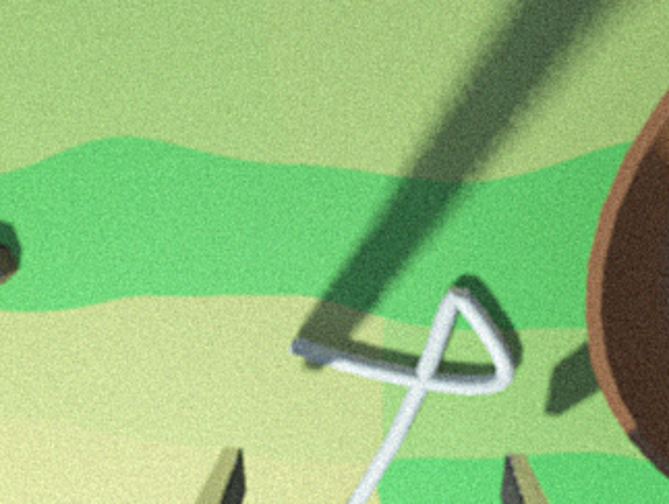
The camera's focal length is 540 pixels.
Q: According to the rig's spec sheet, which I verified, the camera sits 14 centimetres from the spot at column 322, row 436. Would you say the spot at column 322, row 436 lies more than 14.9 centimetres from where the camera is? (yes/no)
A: no
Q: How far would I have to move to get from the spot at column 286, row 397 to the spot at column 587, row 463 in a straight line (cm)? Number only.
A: 7.8
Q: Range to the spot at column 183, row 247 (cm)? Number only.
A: 13.4
